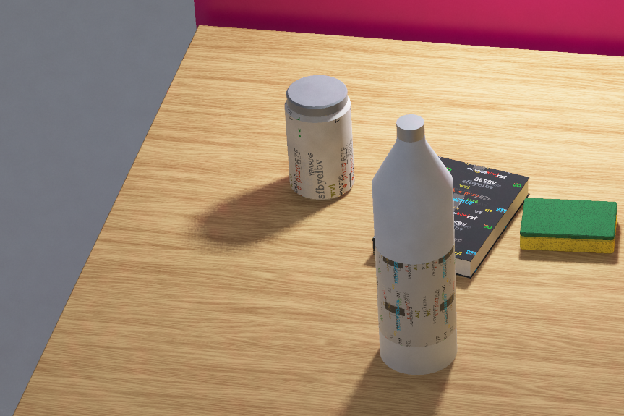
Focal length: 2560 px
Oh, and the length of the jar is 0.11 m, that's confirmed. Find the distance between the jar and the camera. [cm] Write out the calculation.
Physical size = 11.0 cm (from the question)
Edge pixels: (315, 75), (324, 200)
Size in pixels = sqrt((324 - 315)**2 + (200 - 75)**2) = 125 px
Distance = focal length * physical size / size in pixels = 2560 * 11.0 / 125 = 225.3 cm
